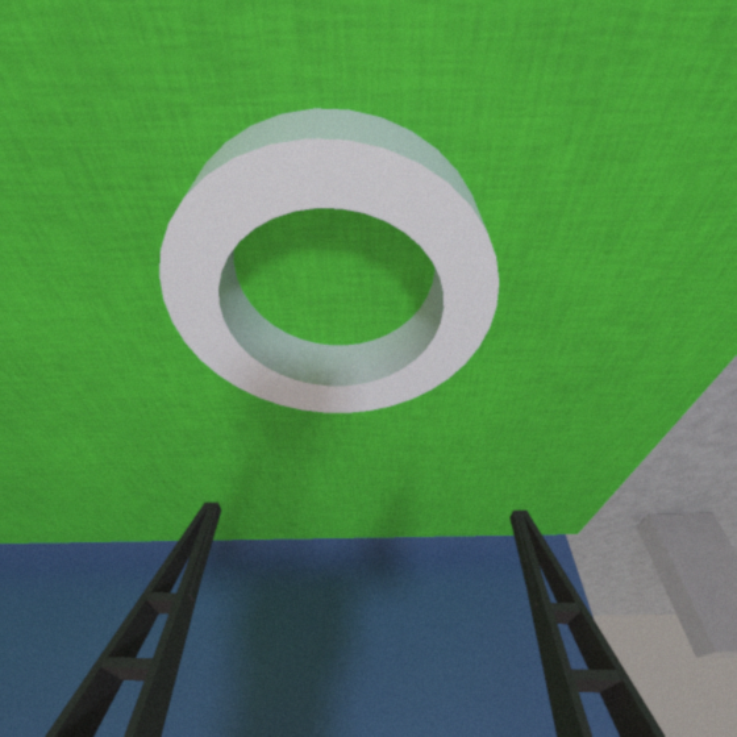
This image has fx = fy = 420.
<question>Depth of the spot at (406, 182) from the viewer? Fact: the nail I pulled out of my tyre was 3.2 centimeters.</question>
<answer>11.3 centimeters.</answer>
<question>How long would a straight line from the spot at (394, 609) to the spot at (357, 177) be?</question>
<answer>35.2 centimeters.</answer>
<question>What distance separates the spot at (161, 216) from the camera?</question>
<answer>14.4 centimeters.</answer>
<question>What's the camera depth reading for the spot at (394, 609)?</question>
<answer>35.5 centimeters.</answer>
